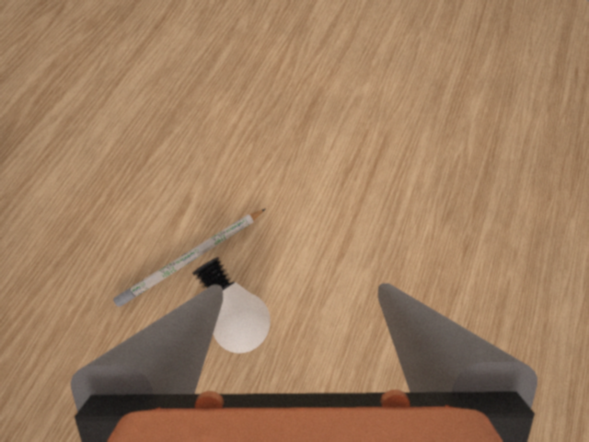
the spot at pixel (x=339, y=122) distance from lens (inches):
13.7
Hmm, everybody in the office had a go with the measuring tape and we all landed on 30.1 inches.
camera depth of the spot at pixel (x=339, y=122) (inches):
30.1
